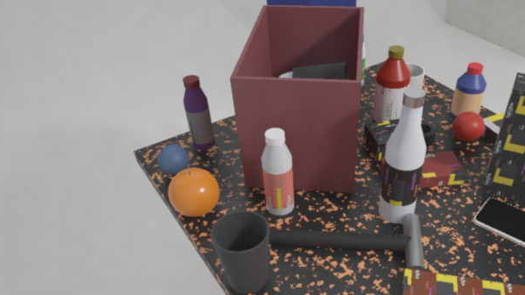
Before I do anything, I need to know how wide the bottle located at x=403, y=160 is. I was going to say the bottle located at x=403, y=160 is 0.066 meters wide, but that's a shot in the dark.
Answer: Around 0.059 meters.
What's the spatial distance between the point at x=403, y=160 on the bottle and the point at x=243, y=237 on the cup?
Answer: Around 0.265 meters.
